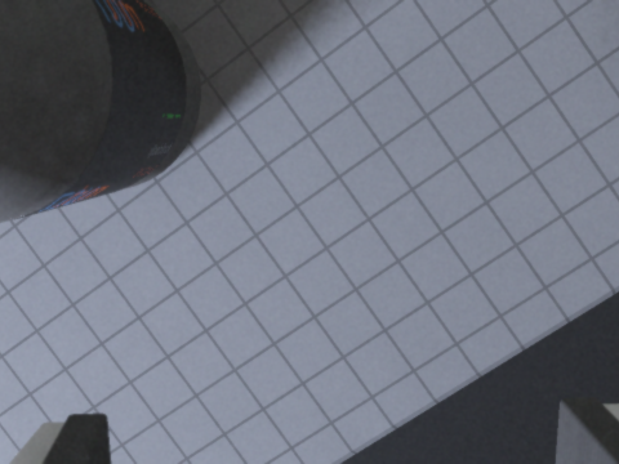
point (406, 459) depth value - 0.663 m
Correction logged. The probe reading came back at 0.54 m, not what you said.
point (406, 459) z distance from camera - 0.54 m
